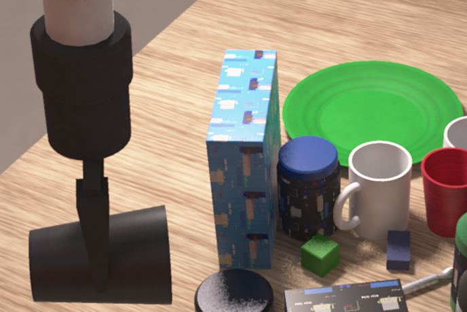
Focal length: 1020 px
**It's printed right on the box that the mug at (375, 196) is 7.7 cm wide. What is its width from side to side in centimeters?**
7.7 cm

